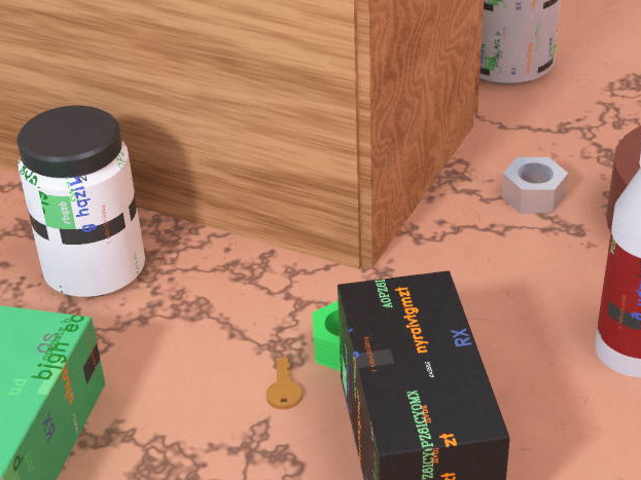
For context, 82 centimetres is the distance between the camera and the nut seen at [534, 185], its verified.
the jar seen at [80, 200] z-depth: 72.4 centimetres
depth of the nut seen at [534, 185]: 82 centimetres
